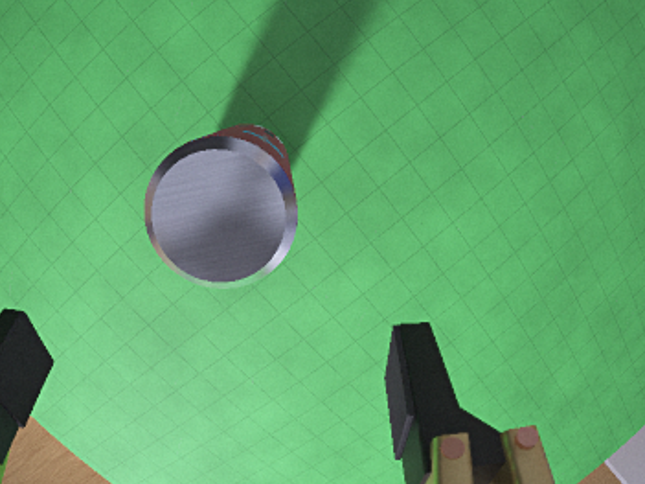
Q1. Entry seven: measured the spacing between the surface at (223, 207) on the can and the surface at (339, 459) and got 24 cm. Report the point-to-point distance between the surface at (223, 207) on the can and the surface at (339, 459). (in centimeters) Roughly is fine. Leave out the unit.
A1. 24

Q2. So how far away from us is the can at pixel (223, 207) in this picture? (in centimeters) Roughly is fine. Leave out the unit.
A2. 11

